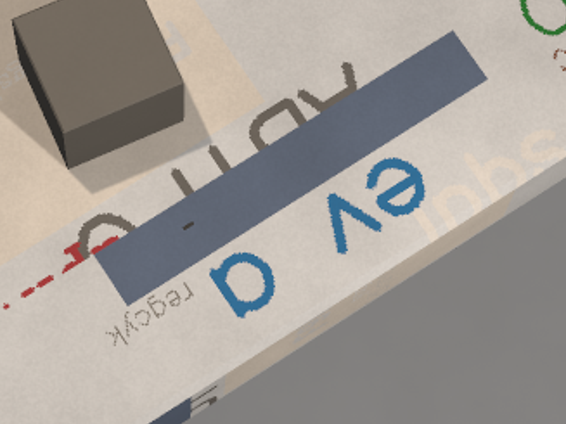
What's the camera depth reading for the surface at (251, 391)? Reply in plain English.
Its depth is about 59.2 inches.
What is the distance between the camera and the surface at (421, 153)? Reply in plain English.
I'd estimate 24.6 inches.
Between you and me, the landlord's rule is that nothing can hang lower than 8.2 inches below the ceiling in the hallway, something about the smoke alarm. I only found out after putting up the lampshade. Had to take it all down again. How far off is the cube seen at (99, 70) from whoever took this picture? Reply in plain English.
It's about 23.5 inches away.
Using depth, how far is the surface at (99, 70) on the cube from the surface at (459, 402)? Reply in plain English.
The distance is about 36.7 inches.
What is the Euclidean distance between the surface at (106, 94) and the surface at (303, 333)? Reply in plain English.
~3 inches
